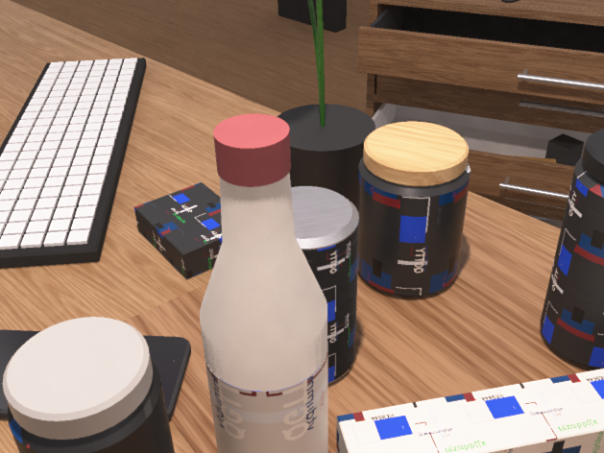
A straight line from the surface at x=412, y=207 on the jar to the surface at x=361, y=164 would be 2.2in long.
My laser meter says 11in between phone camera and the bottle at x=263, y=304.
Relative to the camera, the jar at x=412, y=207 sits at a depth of 18.1in.
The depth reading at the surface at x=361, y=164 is 19.2in.
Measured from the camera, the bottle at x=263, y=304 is 11in away.
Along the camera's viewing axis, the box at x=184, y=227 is 21.4in out.
